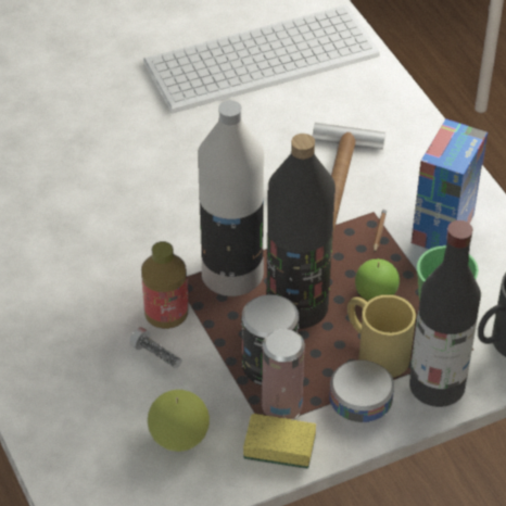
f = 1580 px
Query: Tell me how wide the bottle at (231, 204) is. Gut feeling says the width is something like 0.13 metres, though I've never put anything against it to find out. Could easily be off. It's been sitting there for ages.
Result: Approximately 0.09 metres
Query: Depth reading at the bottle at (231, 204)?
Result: Approximately 2.08 metres
